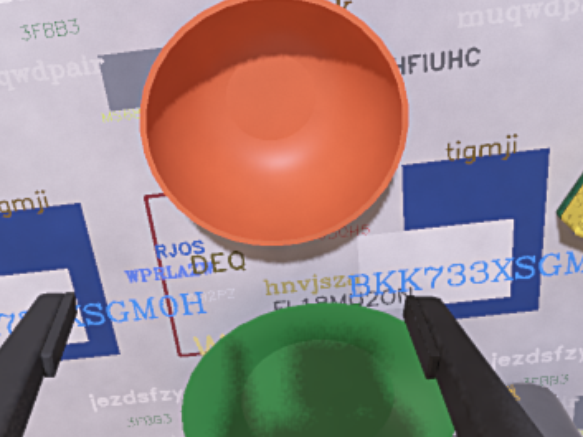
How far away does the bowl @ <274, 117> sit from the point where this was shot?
351 millimeters
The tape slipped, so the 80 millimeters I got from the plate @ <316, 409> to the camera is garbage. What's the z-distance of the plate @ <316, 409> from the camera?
452 millimeters
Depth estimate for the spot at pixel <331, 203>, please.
340 millimeters
